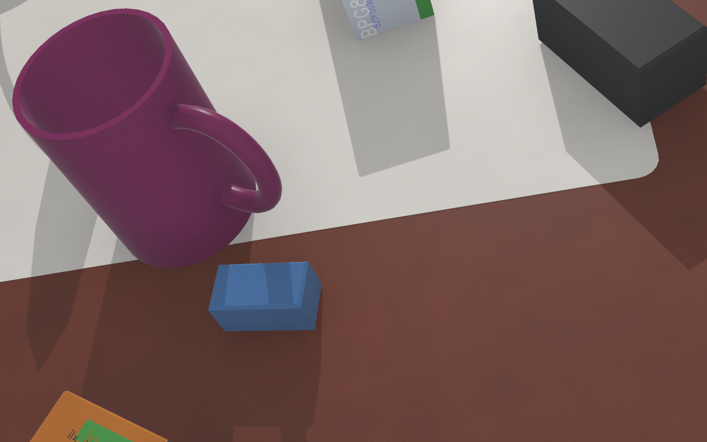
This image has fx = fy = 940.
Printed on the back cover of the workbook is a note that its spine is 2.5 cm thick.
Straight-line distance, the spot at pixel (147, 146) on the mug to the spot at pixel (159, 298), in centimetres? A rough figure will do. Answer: 9 cm
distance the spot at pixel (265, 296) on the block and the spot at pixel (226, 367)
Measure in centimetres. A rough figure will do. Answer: 4 cm
